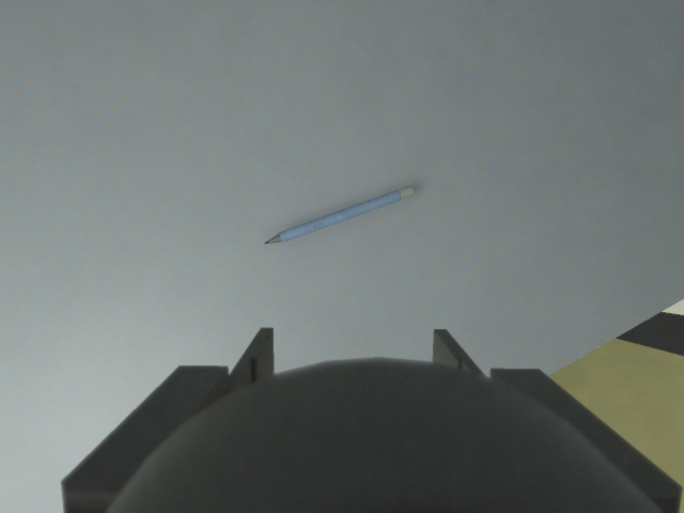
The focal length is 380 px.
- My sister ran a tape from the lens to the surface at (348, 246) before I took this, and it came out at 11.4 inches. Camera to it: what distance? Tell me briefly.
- According to the information above, 11.4 inches.
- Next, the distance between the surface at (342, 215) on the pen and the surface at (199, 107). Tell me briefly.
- It comes to 5.4 inches.
